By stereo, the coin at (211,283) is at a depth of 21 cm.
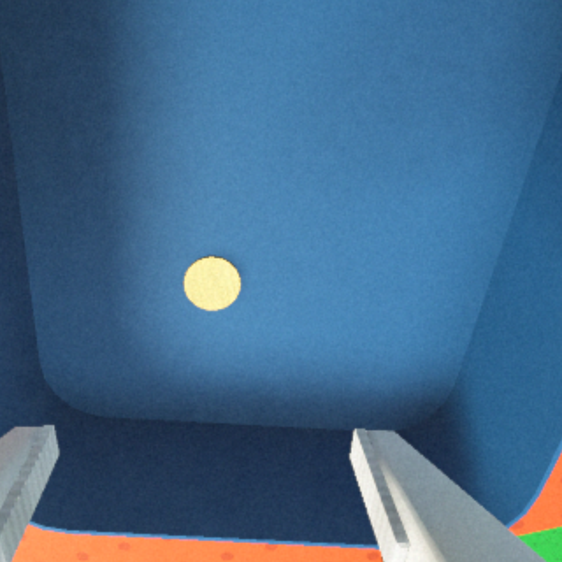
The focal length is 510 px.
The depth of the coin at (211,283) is 21 cm.
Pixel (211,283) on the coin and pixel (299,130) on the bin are 7 cm apart.
